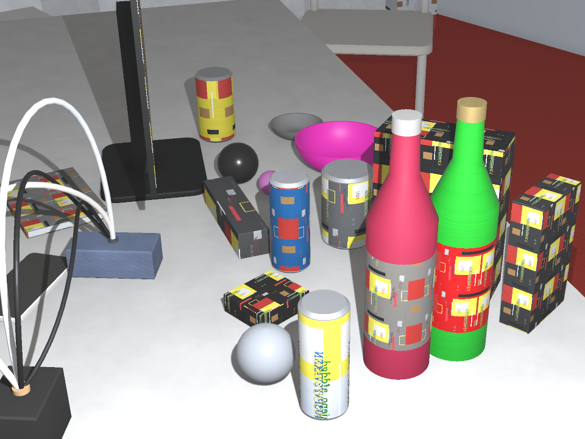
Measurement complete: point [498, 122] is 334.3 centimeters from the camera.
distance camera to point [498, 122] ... 334.3 centimeters.
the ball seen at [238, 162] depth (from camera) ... 139.3 centimeters.
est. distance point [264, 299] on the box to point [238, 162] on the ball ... 36.2 centimeters.
